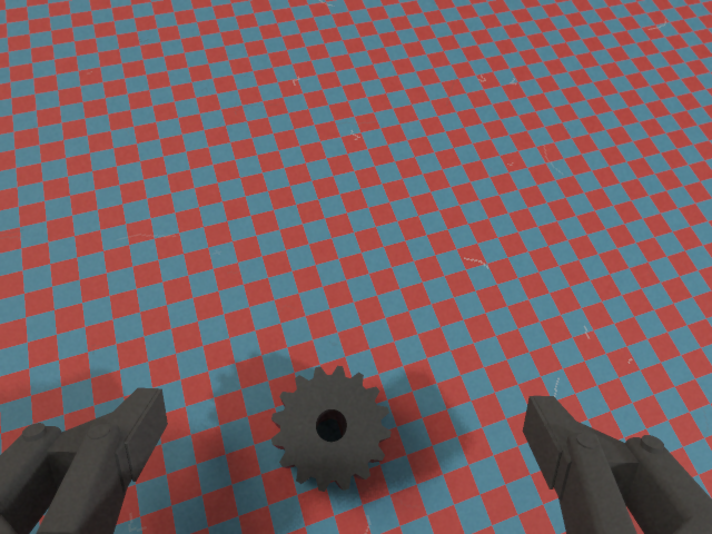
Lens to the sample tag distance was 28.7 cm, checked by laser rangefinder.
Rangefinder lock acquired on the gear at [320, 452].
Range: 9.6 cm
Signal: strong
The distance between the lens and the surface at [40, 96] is 14.9 cm.
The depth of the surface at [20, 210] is 13.2 cm.
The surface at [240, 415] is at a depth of 11.5 cm.
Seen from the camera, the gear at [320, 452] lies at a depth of 9.6 cm.
